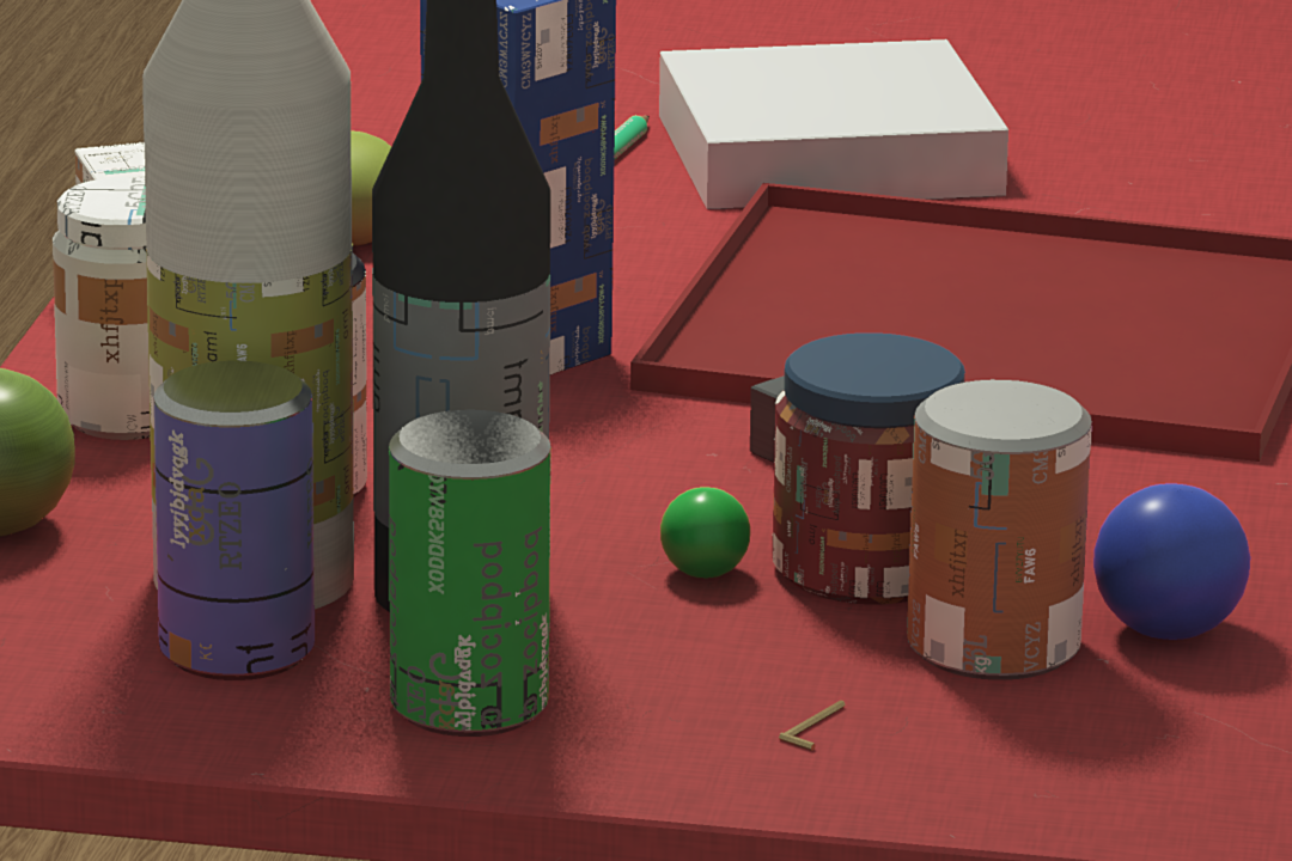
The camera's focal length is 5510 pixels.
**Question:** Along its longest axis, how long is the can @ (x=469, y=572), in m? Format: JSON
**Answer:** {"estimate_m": 0.13}

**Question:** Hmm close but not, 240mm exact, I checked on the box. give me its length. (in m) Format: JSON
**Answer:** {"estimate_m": 0.24}

